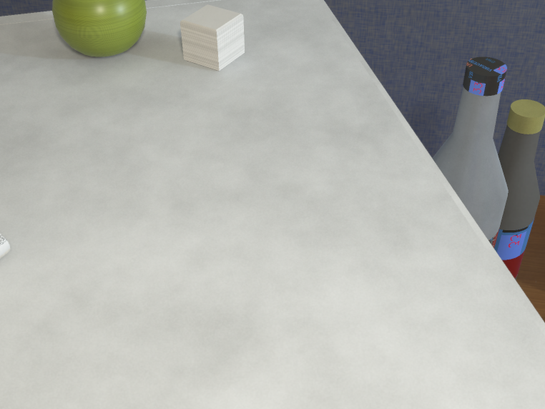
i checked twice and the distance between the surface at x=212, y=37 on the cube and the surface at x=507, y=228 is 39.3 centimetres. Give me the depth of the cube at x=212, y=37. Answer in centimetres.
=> 58.4 centimetres
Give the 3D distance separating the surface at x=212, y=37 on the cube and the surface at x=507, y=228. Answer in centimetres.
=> 39.3 centimetres
